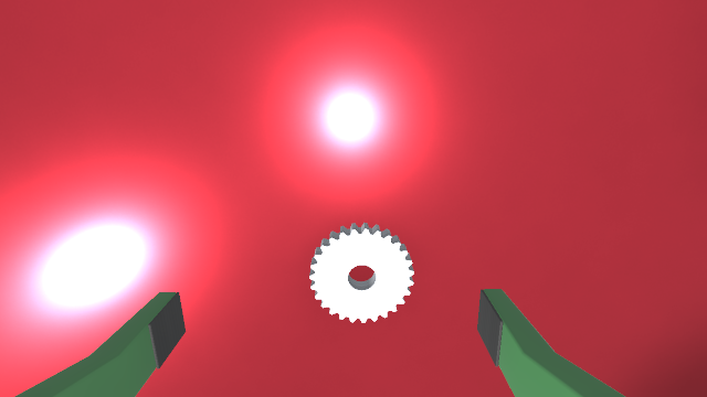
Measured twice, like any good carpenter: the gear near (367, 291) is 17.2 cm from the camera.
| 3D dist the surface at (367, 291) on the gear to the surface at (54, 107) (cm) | 15.5 |
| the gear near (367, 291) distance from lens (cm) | 17.2 |
